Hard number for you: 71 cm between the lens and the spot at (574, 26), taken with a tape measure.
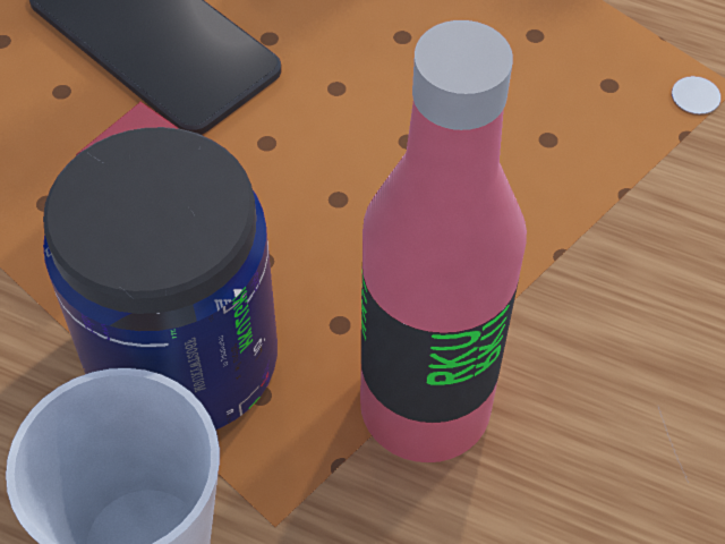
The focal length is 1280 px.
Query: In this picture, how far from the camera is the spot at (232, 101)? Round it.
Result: about 67 cm
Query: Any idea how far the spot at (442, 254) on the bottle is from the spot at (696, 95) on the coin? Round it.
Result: about 30 cm
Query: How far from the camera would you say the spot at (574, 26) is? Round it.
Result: 71 cm
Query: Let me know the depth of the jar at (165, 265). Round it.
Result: about 48 cm
